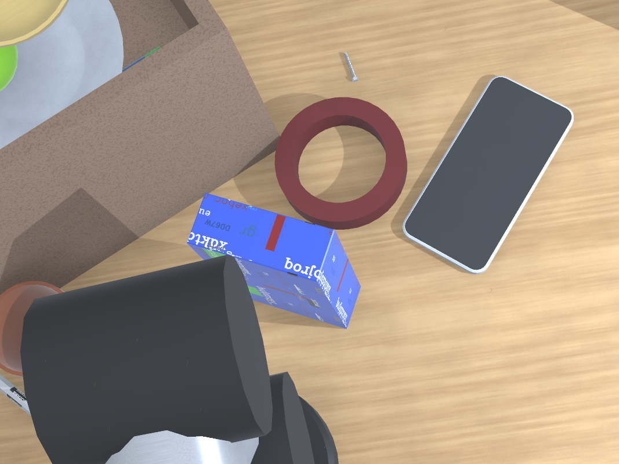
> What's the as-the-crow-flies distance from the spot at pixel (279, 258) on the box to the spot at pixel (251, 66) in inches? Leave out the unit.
11.2
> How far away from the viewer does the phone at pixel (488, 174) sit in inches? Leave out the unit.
33.4
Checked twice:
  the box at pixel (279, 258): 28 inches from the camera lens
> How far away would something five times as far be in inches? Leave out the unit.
140
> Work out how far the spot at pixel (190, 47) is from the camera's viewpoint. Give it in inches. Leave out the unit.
27.9
